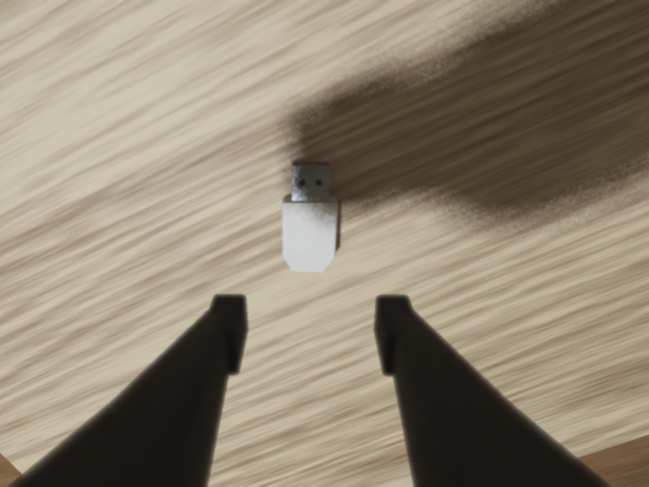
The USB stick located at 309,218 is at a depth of 15.3 cm.
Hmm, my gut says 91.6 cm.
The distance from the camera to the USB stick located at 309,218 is 15.3 cm.
